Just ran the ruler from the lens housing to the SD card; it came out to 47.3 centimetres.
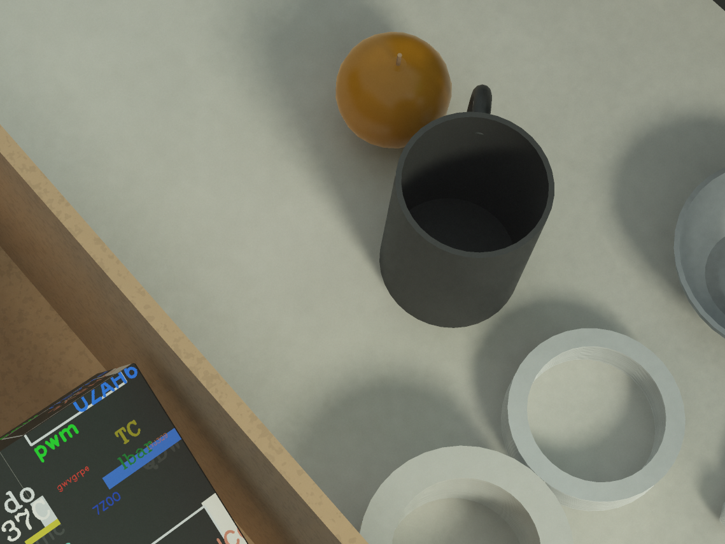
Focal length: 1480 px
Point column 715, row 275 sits 85.4 centimetres from the camera.
